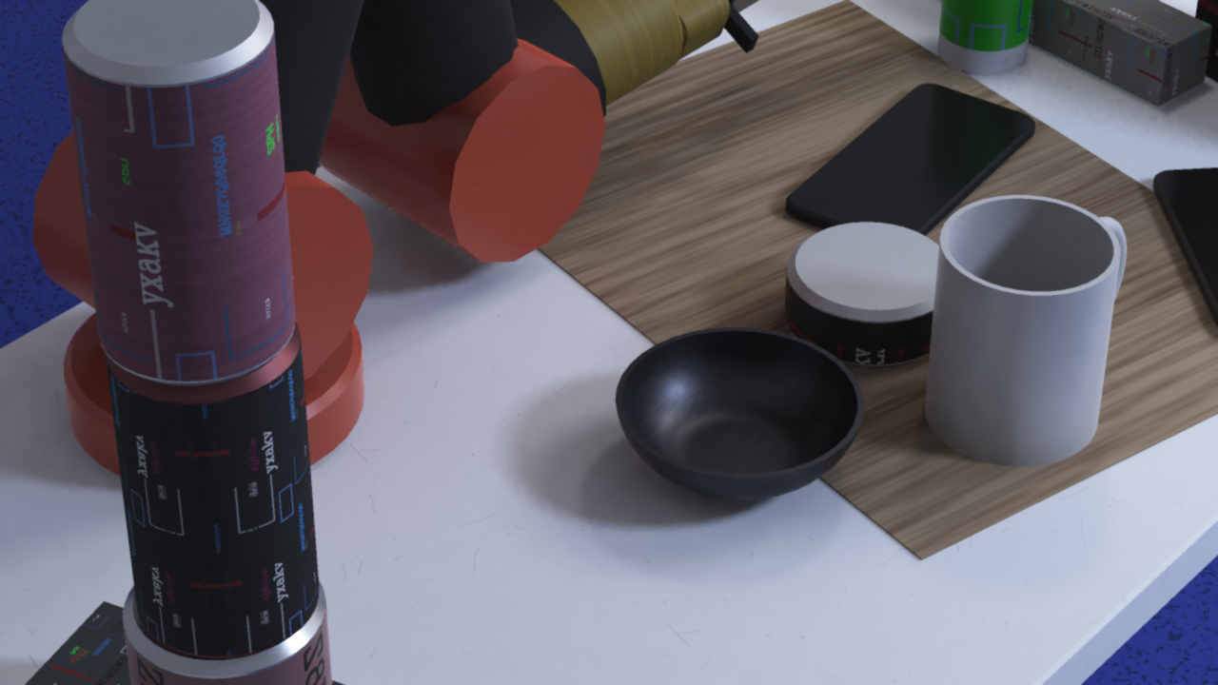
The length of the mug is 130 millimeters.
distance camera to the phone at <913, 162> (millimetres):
1554
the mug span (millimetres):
130
